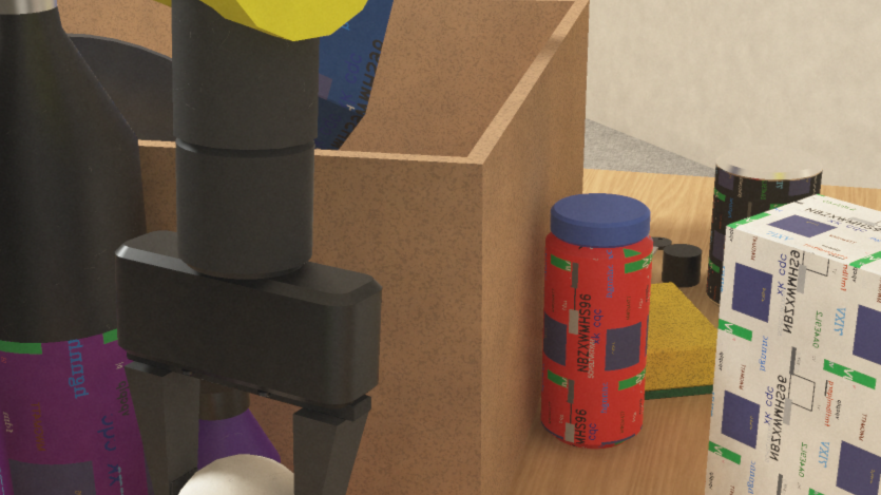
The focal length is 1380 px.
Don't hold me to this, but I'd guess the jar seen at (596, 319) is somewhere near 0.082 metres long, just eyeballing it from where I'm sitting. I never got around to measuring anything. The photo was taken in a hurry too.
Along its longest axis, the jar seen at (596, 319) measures 0.151 metres.
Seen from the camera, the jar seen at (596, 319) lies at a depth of 0.791 metres.
